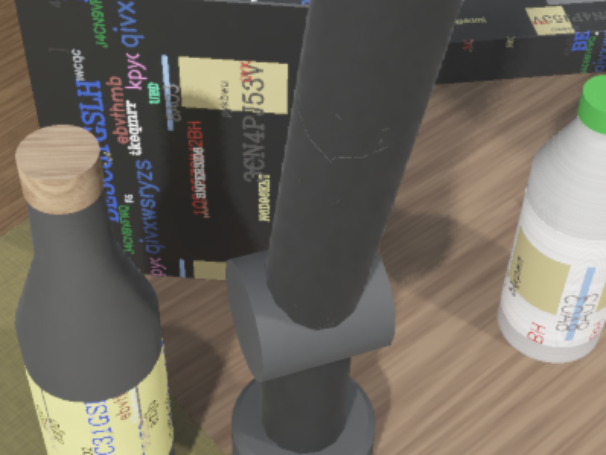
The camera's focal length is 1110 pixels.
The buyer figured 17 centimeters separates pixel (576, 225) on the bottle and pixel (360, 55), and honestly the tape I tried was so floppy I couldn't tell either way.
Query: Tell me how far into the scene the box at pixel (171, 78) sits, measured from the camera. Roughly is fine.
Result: approx. 55 centimeters
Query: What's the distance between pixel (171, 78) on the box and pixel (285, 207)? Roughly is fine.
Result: approx. 17 centimeters
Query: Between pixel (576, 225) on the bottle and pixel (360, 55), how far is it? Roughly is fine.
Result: approx. 27 centimeters
